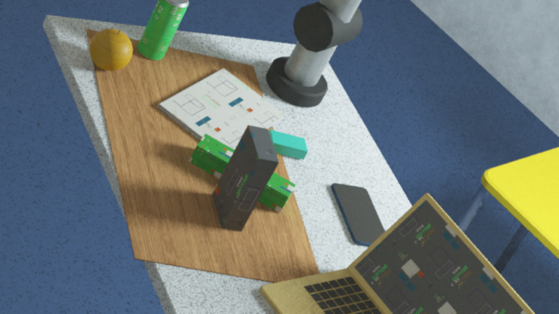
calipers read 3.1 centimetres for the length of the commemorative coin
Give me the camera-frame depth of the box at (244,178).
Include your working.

True size ~ 17.7 cm
Edge pixels: (220, 225), (269, 132)
Size in the image = sqrt((269 - 220)**2 + (225 - 132)**2) = 105 px
Focal length ~ 1800 px
Distance = focal length * true size / size in the image = 1800 * 17.7 / 105 = 303.4 cm
